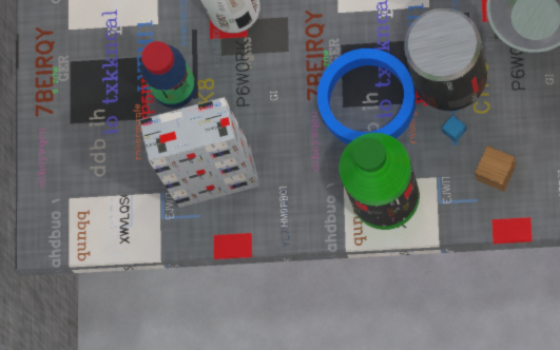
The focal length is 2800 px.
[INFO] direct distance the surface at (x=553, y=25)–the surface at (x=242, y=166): 35cm.
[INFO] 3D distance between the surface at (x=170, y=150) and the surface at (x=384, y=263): 91cm.
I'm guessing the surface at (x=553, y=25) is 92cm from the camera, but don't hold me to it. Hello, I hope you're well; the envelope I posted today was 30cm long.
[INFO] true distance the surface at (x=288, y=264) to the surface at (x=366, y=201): 86cm.
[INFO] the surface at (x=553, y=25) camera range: 278cm.
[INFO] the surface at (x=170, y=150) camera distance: 262cm.
